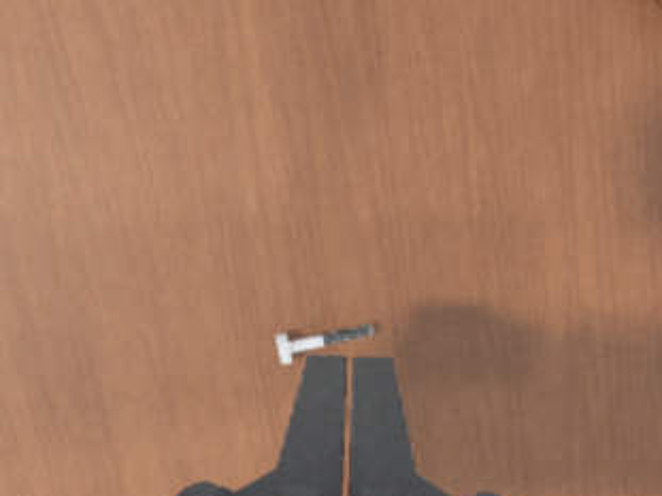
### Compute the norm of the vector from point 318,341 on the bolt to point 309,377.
6.8cm

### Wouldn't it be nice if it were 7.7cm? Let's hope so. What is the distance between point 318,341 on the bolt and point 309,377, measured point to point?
6.8cm

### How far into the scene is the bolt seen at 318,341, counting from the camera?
19.4cm

